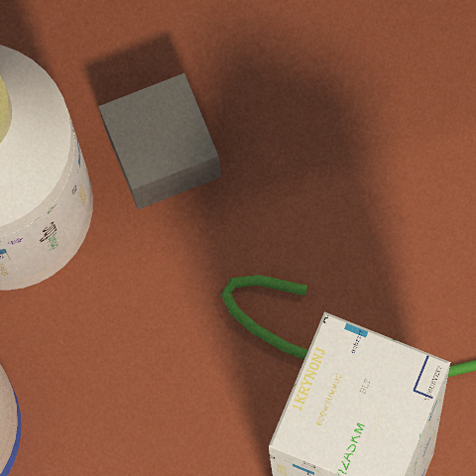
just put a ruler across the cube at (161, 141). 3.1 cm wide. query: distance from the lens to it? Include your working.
Actual size ≈ 3.1 cm (as stated)
Edges: (117, 158), (204, 123)
Size in pixels = sqrt((204 - 117)^2 + (158 - 123)^2) = 94 px
Focal length ≈ 3330 px
Depth = focal length * actual size / size in pixels = 3330 * 3.1 / 94 = 109.8 cm
